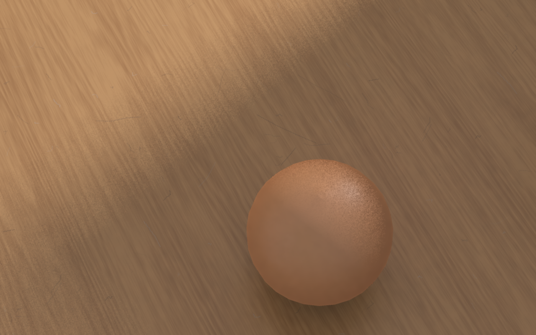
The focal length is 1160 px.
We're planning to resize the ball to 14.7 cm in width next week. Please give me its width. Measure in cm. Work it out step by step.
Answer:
Distance ≈ 43.9 cm
Edges: (247, 224), (392, 240)
Size in pixels = √((392 - 247)² + (240 - 224)²) = 146 px
Actual size = distance · size in pixels / focal length = 43.9 · 146 / 1160 = 5.5 cm
